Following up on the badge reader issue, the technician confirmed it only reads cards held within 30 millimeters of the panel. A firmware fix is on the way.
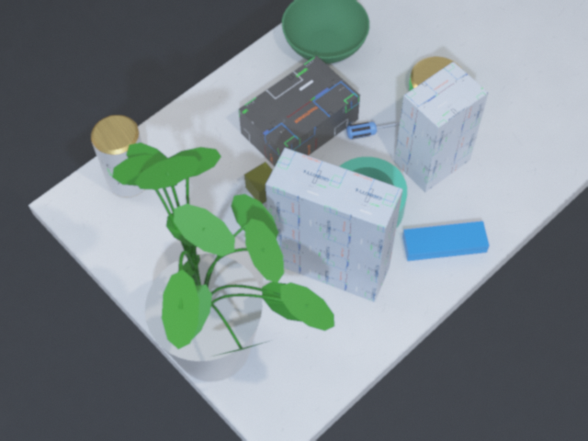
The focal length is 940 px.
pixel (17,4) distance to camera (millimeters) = 2454
